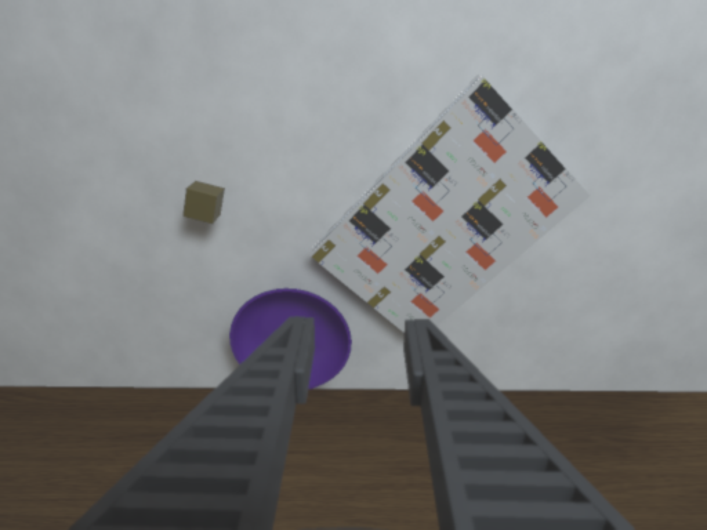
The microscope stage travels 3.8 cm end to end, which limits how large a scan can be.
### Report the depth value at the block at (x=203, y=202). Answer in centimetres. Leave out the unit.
34.6

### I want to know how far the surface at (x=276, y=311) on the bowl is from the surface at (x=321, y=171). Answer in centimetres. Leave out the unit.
13.1

